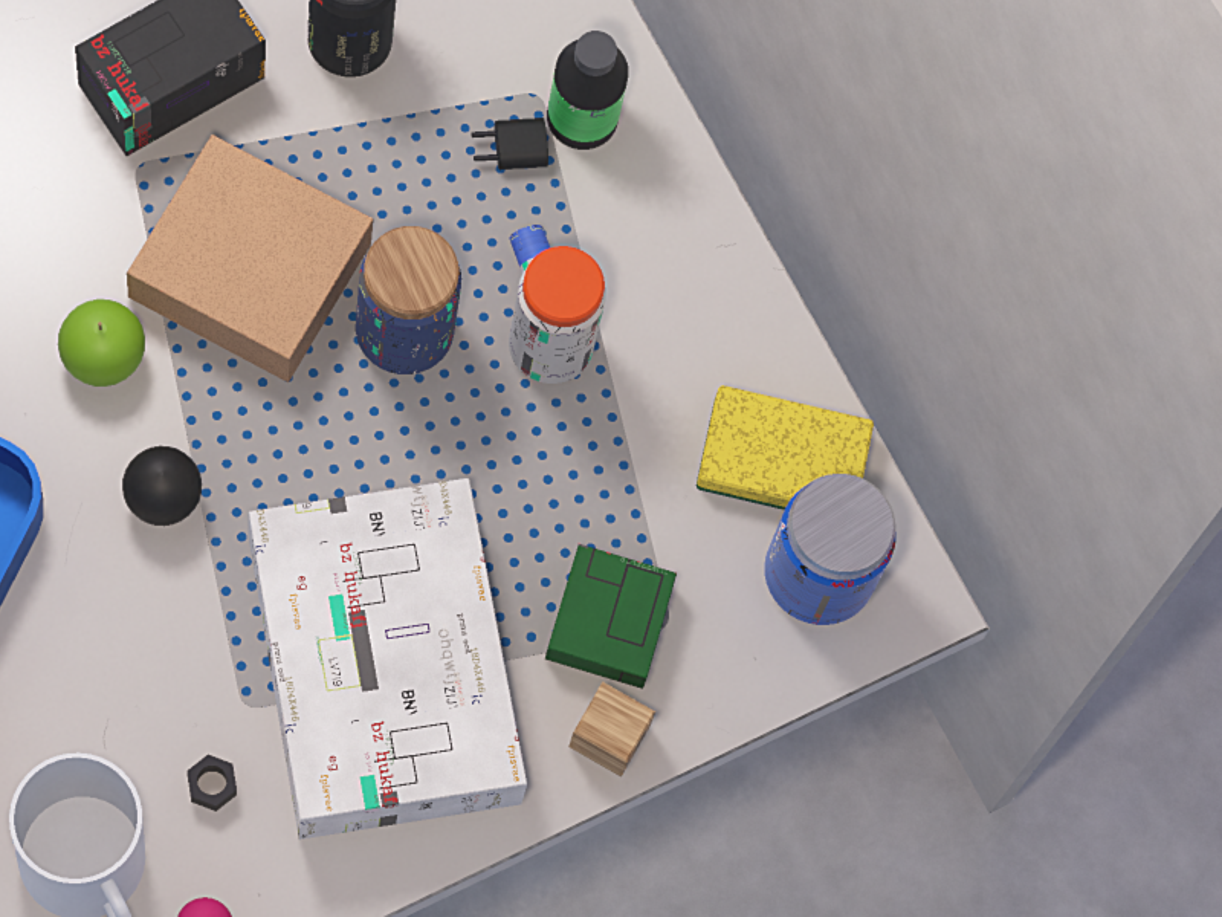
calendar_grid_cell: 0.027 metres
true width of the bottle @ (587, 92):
0.05 metres
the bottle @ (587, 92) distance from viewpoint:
2.83 metres
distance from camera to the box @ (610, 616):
2.75 metres
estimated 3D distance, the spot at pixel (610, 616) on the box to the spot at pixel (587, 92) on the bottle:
0.38 metres
